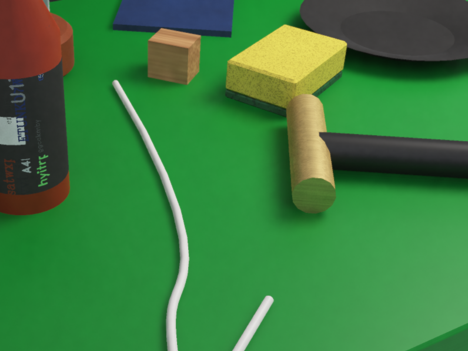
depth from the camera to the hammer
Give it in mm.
It's roughly 514 mm from the lens.
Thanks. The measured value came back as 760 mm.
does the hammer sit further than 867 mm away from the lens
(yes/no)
no
